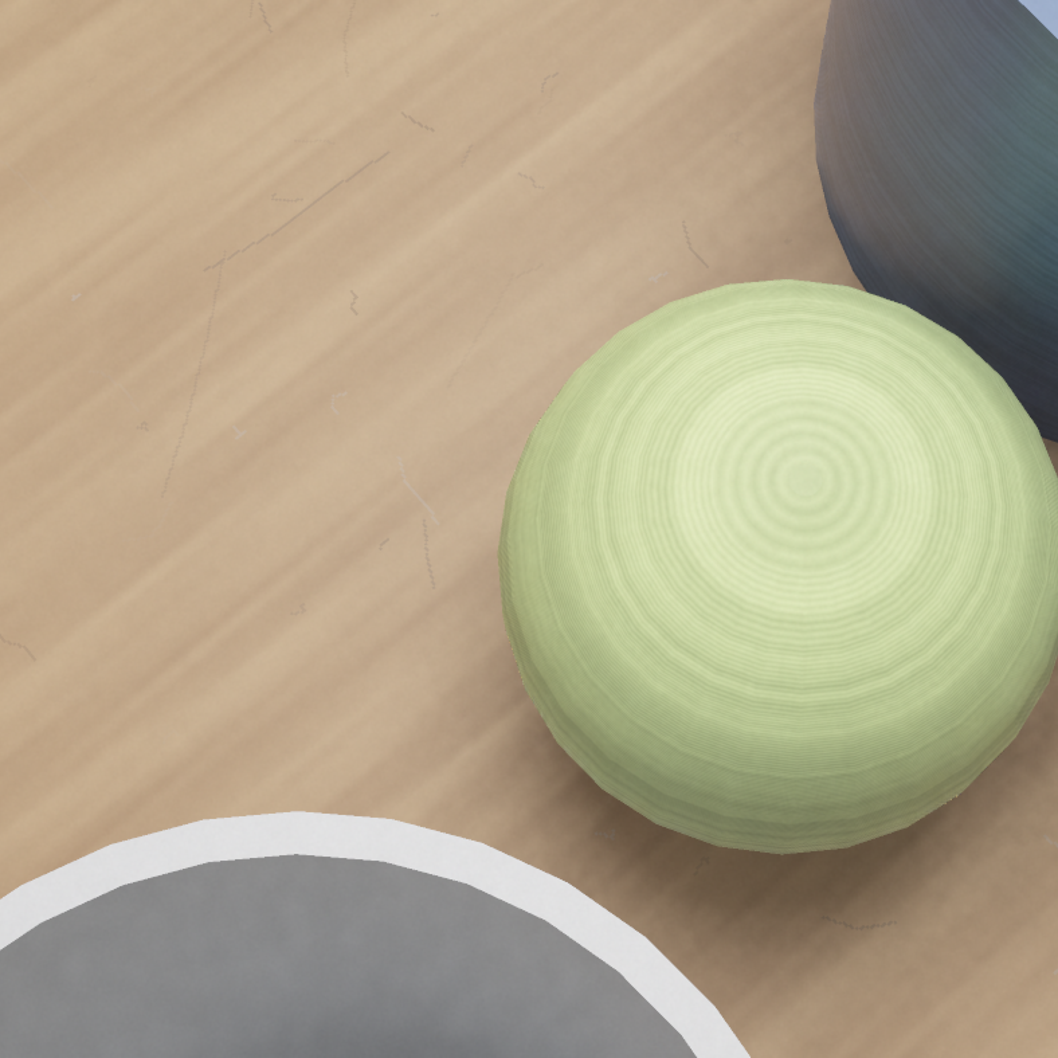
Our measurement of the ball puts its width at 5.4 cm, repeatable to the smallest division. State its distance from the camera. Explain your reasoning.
Real size = 5.4 cm (as stated)
Edge pixels: (582, 363), (986, 767)
Size in the image = √((986 − 582)² + (767 − 363)²) = 571 px
Focal length ≈ 2240 px
Depth = focal length × real size ÷ size in the image = 2240 × 5.4 ÷ 571 = 21.2 cm
